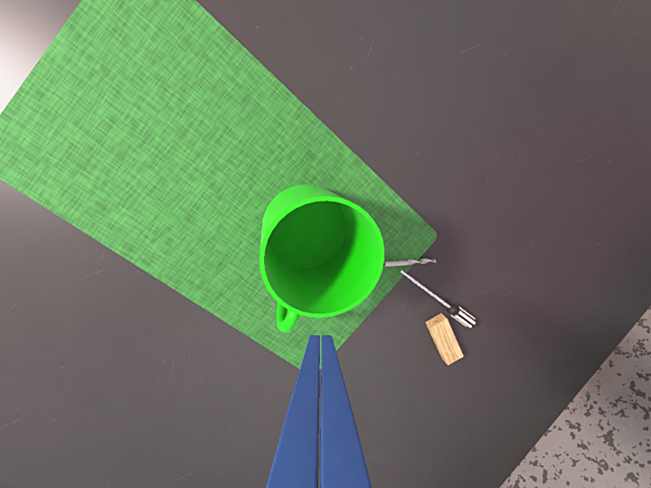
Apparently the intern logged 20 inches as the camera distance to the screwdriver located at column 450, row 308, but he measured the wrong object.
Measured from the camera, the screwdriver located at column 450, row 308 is 14.7 inches away.
